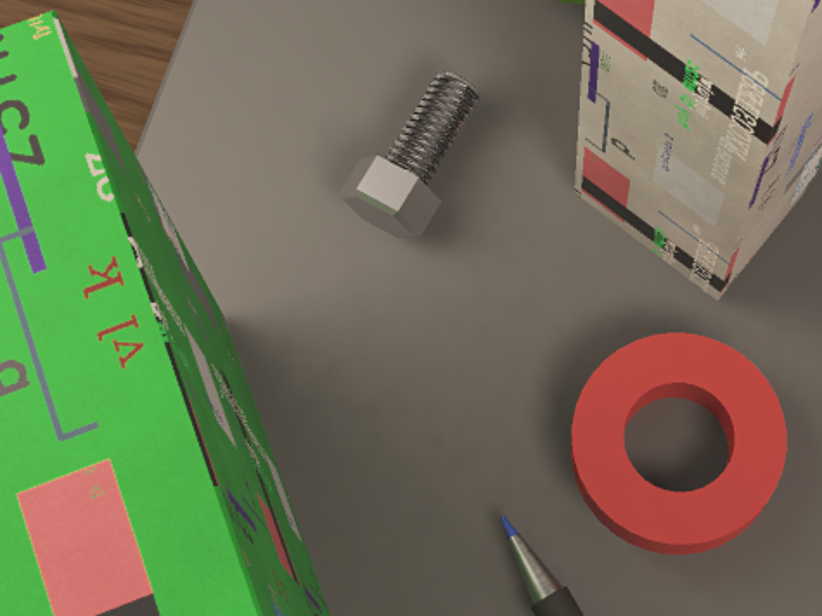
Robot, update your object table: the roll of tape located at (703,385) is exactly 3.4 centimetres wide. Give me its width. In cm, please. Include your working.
Real size ≈ 3.4 cm, as given
So the width is 3.4 cm.
